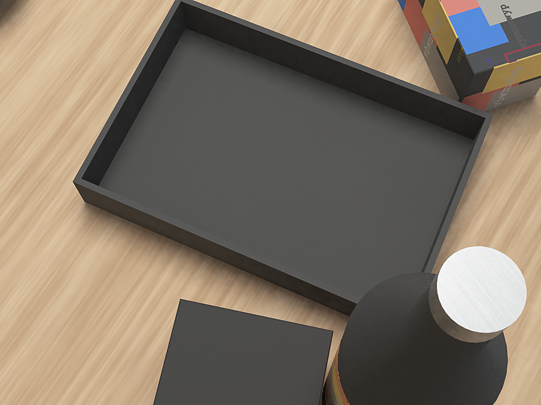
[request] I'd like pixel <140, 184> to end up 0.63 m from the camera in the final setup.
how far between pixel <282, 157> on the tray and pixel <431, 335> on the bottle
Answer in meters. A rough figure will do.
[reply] Straight line: 0.33 m.
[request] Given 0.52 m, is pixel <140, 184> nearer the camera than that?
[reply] No
